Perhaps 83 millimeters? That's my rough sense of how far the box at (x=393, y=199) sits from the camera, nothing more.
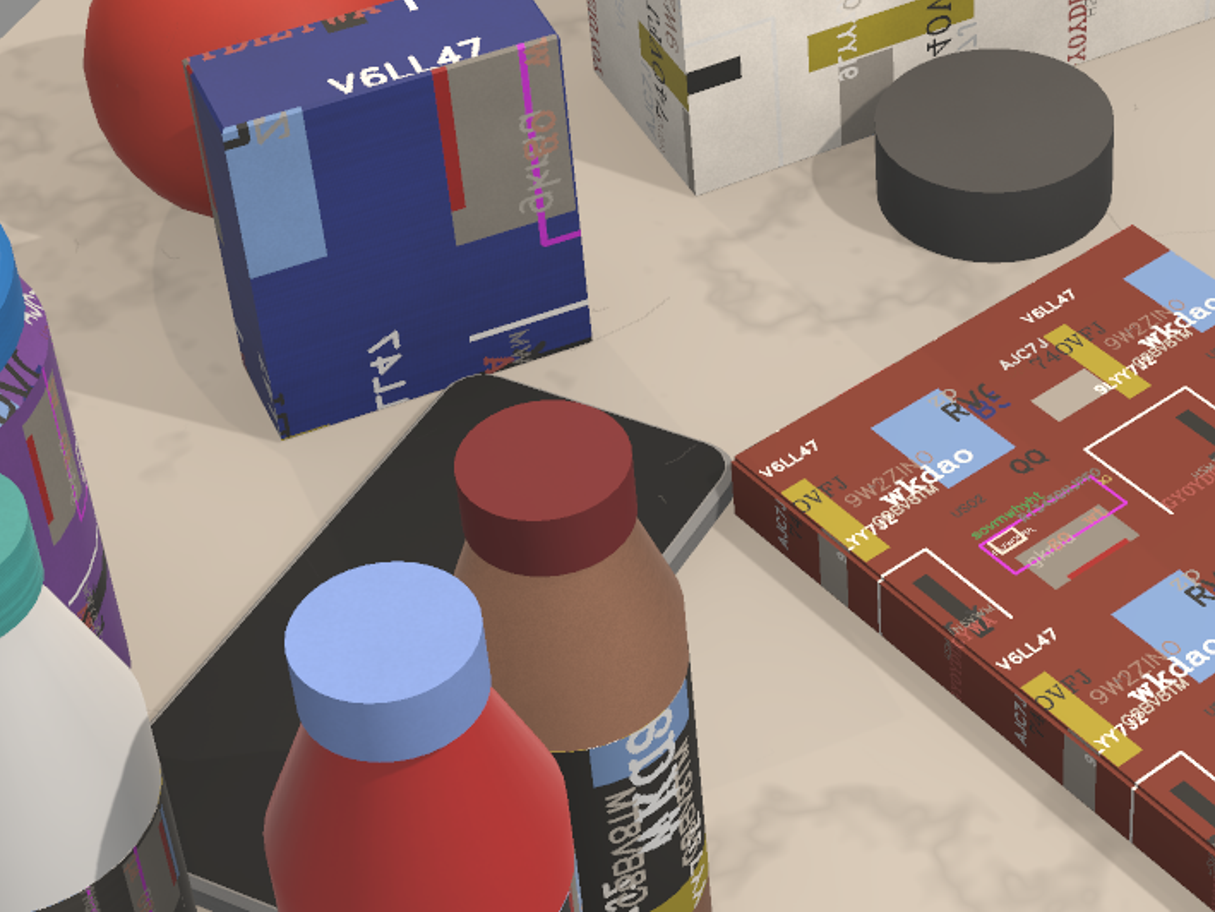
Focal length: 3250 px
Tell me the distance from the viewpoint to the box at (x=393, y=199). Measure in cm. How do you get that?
Actual span ≈ 7.9 cm
Edge pixels: (221, 252), (571, 155)
Span in pixels = √((571 − 221)² + (252 − 155)²) = 363 px
Depth = focal length × actual span ÷ span in pixels = 3250 × 7.9 ÷ 363 = 70.7 cm
